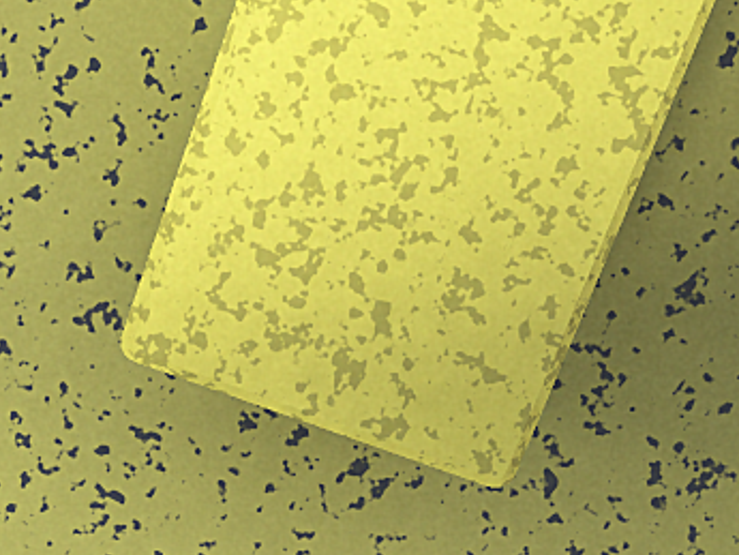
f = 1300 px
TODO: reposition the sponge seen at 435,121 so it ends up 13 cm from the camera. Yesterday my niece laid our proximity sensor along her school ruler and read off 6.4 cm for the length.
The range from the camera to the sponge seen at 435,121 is 17.8 cm.
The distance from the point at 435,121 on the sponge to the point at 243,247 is 3.1 cm.
